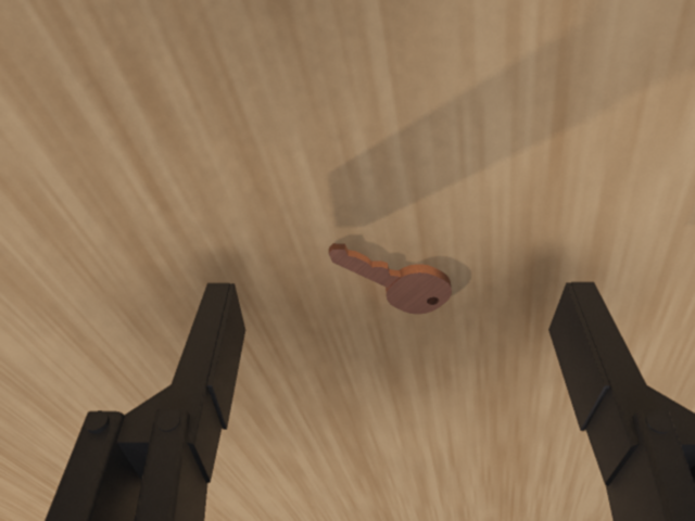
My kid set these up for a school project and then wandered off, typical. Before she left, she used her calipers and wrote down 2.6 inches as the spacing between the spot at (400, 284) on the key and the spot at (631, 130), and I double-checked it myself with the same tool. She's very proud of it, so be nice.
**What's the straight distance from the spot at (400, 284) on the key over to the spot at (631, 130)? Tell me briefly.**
It comes to 2.6 inches.

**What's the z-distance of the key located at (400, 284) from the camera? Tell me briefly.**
The depth is 5.9 inches.

